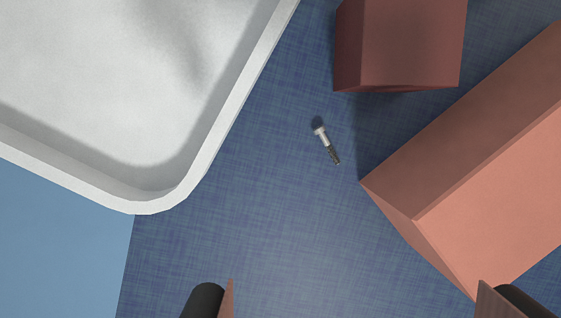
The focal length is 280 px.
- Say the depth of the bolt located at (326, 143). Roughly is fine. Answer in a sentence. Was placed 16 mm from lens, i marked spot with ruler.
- Roughly 16 cm. The 16 mm figure must have the wrong number or unit.
